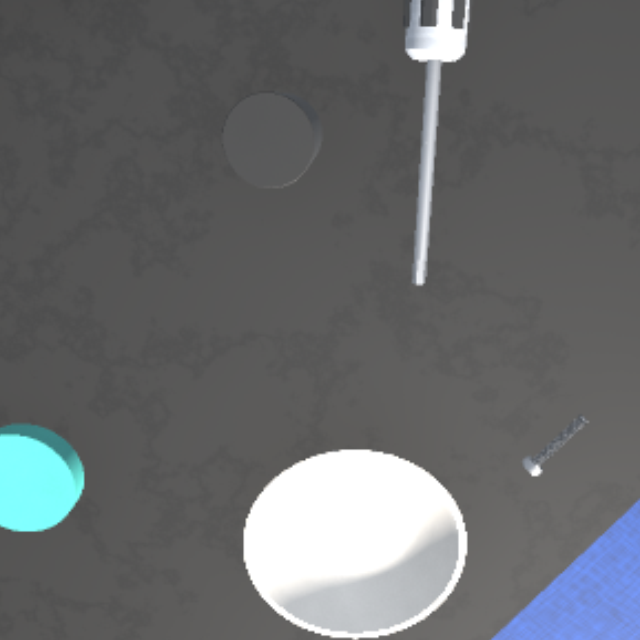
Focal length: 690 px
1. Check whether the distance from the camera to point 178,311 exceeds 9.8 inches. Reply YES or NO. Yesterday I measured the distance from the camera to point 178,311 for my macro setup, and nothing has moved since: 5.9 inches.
NO
